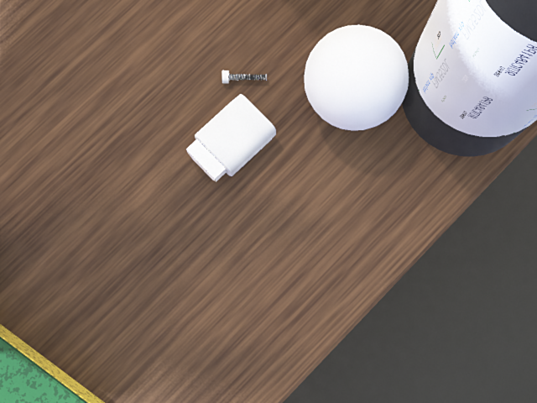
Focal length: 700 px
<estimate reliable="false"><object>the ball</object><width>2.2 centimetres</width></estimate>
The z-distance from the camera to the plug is 38.8 centimetres.
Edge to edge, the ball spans 5.5 centimetres.
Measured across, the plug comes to 3.1 centimetres.
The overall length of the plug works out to 4.4 centimetres.
